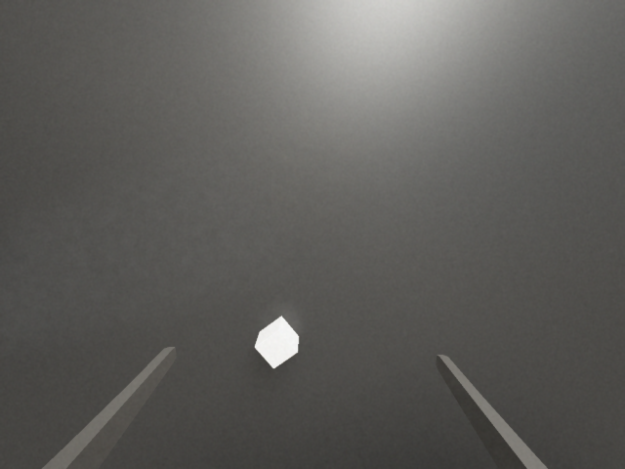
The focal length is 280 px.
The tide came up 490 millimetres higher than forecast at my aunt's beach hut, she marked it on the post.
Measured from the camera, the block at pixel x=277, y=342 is 224 millimetres away.
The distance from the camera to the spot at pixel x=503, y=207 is 230 millimetres.
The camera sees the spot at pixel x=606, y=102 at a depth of 216 millimetres.
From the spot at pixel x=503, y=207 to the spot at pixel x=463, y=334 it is 115 millimetres.
